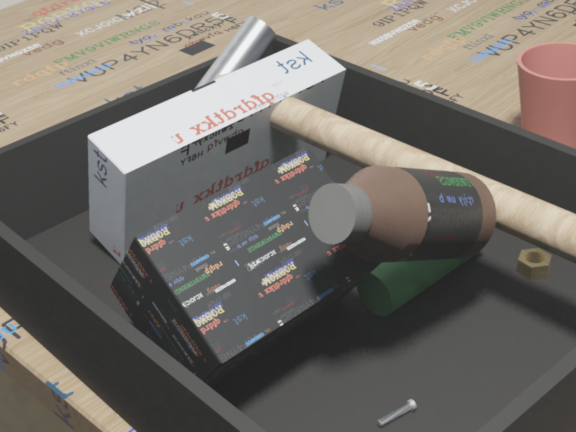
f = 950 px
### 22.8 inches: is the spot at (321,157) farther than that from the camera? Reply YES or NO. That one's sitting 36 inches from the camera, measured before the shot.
YES

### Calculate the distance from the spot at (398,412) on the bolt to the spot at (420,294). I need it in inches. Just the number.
5.3

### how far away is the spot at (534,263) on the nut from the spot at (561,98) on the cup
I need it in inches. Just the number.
7.1

